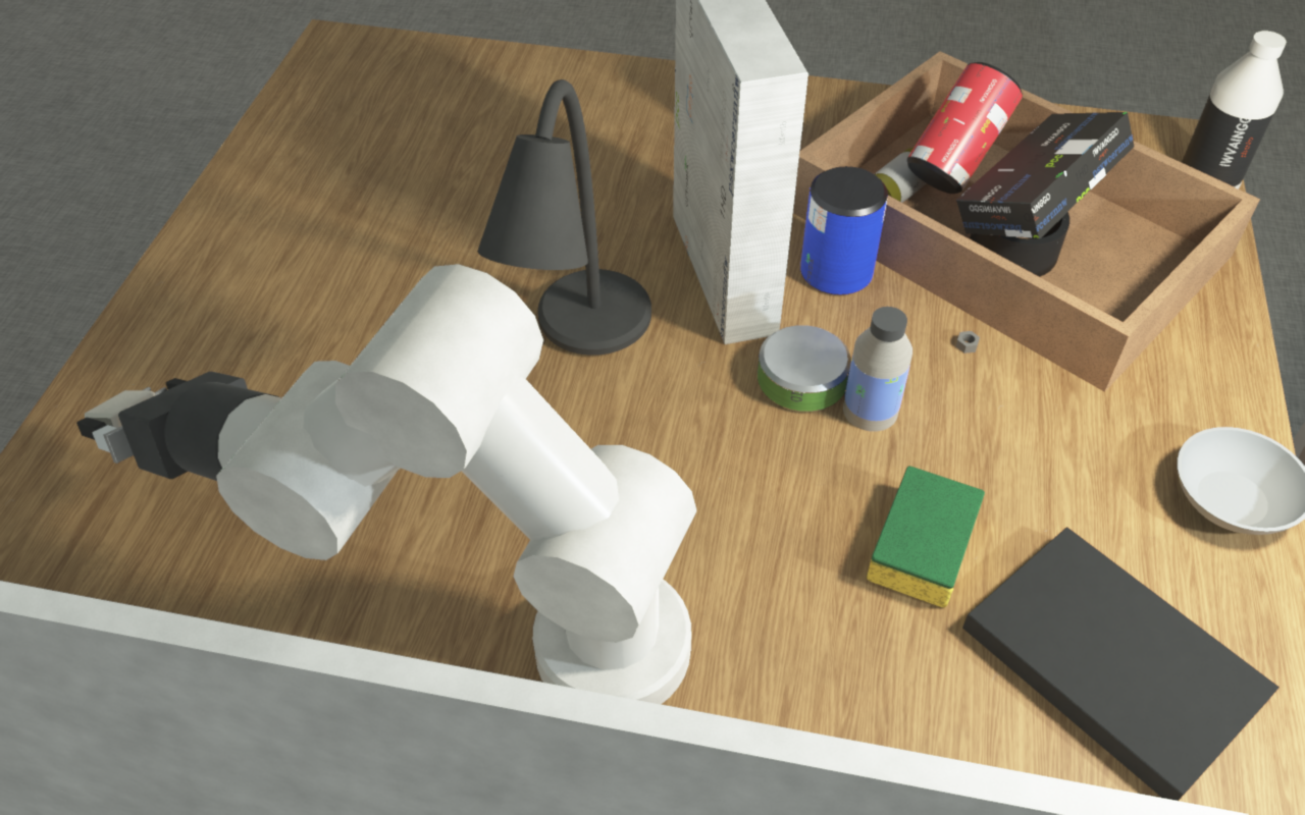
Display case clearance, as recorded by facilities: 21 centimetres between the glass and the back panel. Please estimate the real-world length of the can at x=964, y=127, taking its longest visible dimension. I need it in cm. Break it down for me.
Distance from the camera ≈ 120.9 cm
Edges: (928, 183), (1001, 70)
Apparent size = √((1001 − 928)² + (183 − 70)²) = 135 px
Focal length ≈ 1190 px
Real size = distance from the camera × apparent size ÷ focal length = 120.9 × 135 ÷ 1190 = 13.7 cm
